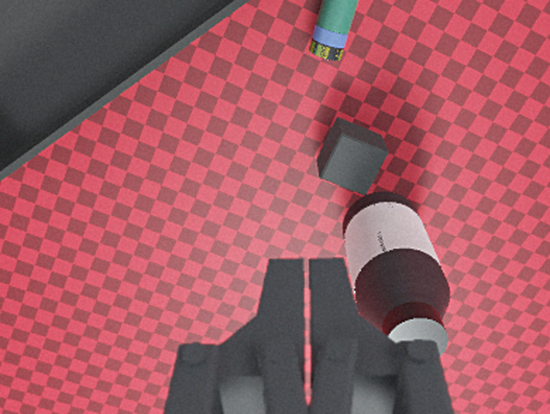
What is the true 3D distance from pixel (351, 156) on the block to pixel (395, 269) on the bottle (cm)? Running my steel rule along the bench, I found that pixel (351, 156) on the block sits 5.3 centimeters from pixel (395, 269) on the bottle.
5.3
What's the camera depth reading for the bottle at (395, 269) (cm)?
23.7
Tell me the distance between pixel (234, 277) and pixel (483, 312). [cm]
13.4
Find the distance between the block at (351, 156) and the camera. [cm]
26
